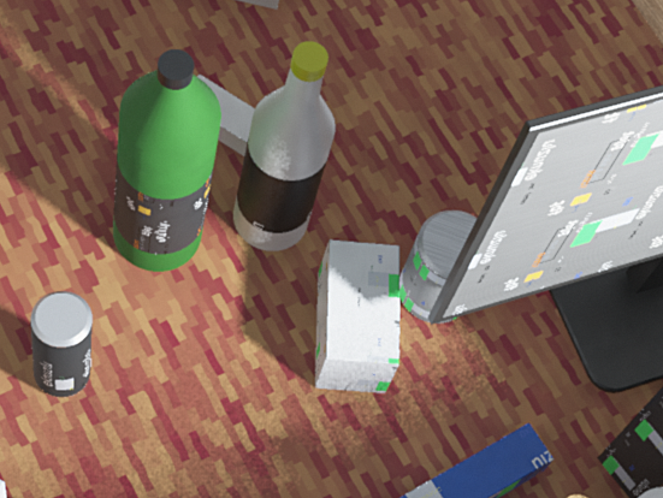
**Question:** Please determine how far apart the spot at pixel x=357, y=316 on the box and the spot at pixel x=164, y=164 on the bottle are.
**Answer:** 0.25 metres

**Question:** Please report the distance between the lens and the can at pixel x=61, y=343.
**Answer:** 1.39 metres

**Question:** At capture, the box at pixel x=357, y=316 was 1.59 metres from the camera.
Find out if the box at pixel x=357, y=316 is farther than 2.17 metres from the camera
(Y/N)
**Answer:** N

